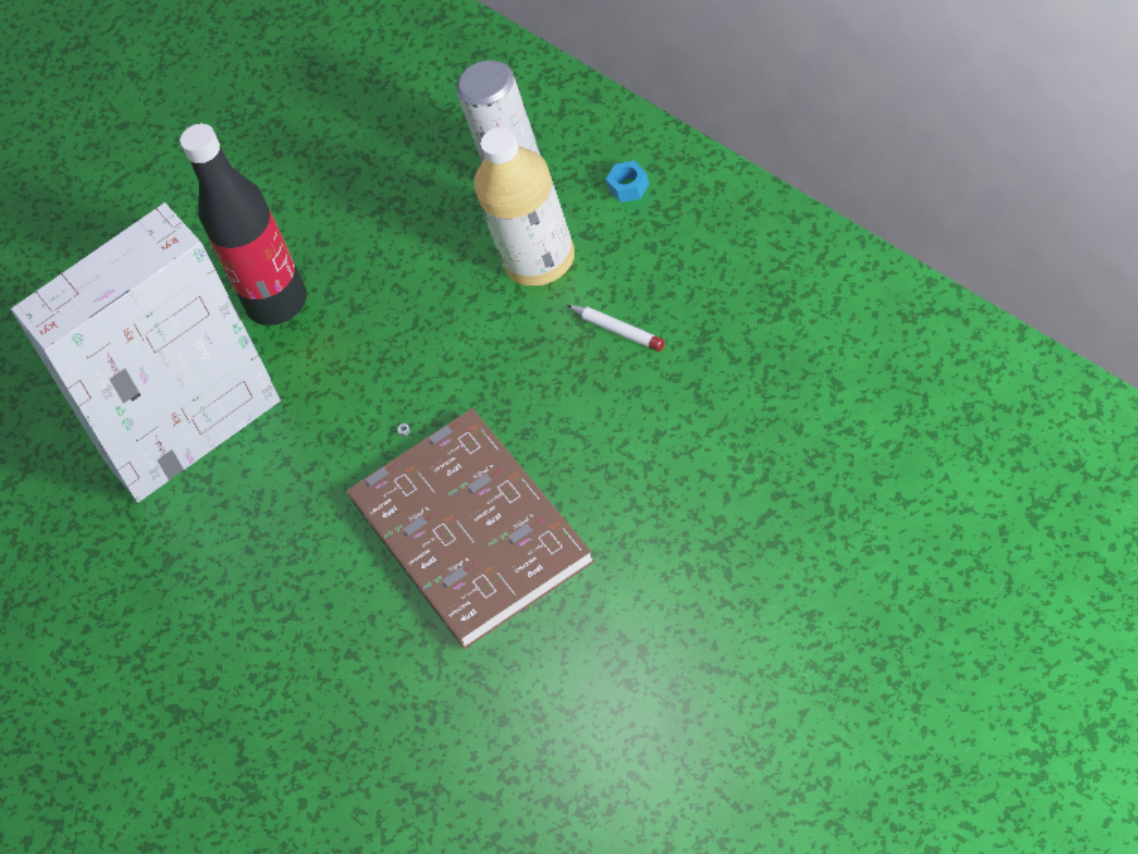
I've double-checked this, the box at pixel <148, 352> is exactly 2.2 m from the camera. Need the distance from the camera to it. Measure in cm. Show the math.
Distance from the camera ≈ 220.0 cm (as stated)
Answer: 220.0 cm
